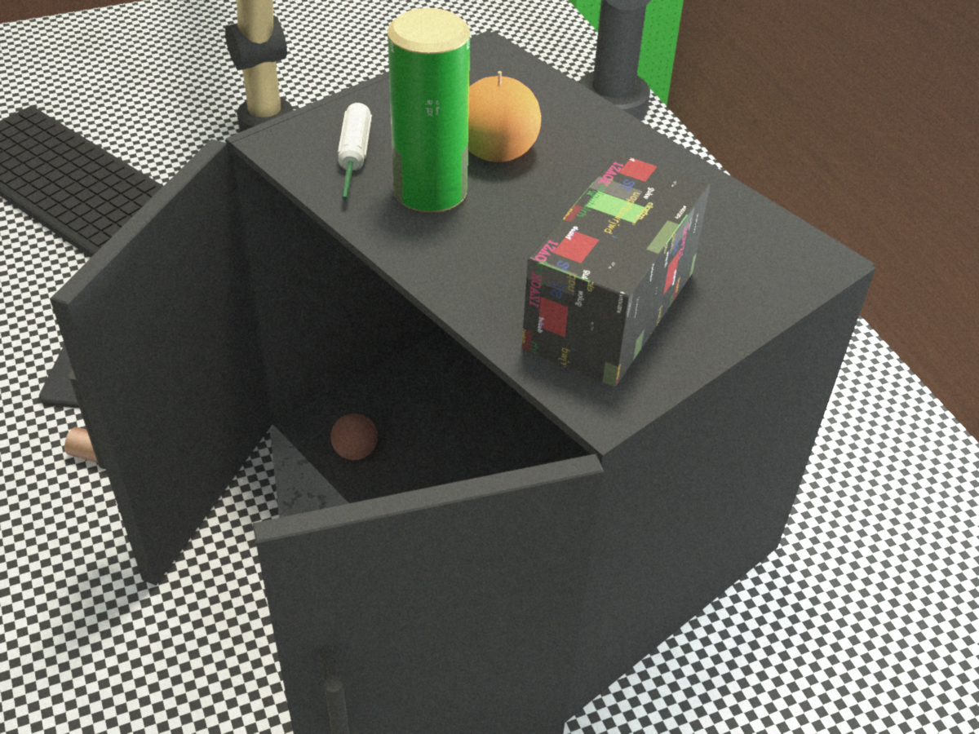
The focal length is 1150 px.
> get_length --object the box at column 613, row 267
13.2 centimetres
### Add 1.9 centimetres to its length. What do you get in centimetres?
15.1 centimetres

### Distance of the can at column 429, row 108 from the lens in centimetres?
about 68.7 centimetres

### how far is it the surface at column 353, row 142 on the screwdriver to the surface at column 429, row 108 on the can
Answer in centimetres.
about 10 centimetres

